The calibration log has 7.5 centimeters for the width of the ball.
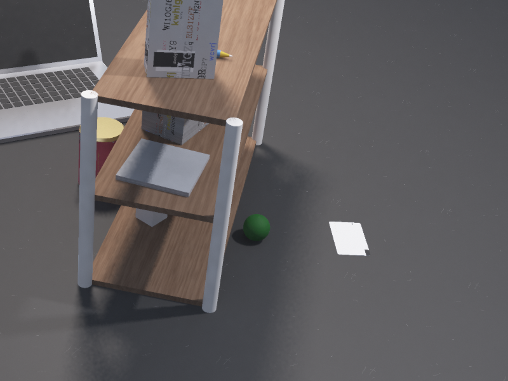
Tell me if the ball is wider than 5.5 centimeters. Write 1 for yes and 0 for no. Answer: 1
